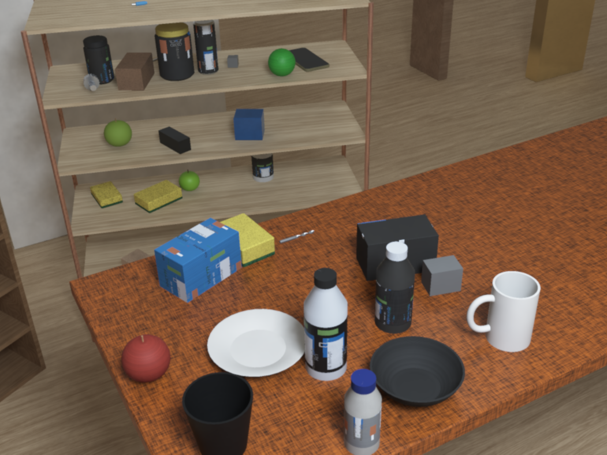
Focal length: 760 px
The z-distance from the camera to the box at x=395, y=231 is 123.7 centimetres.
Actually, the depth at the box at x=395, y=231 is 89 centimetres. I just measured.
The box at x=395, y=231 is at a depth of 89 centimetres.
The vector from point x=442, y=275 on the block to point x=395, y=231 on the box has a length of 7.7 centimetres.
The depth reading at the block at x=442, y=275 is 85.8 centimetres.
